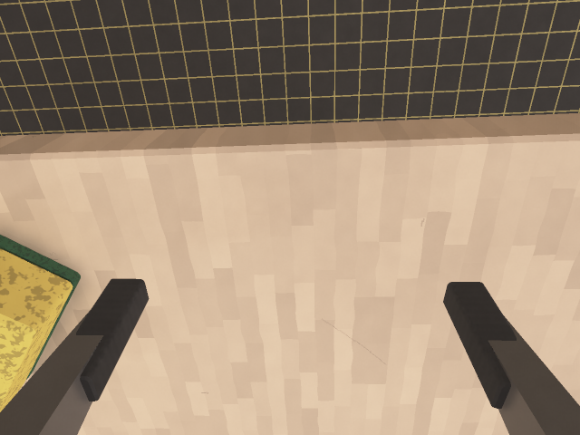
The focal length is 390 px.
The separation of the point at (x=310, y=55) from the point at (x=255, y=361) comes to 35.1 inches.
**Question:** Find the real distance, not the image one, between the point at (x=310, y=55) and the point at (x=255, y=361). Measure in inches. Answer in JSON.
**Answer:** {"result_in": 35.1}

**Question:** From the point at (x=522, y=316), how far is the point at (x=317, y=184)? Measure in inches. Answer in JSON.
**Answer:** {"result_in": 5.9}

